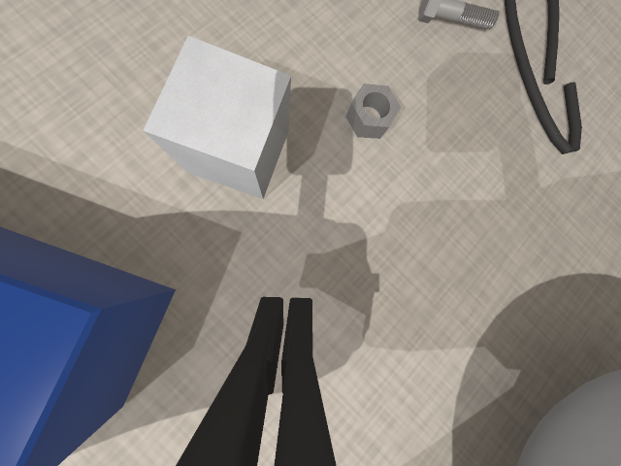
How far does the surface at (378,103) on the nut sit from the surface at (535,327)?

16.8 centimetres.

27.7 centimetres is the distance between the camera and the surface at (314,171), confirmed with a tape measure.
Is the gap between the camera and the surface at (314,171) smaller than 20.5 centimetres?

No.

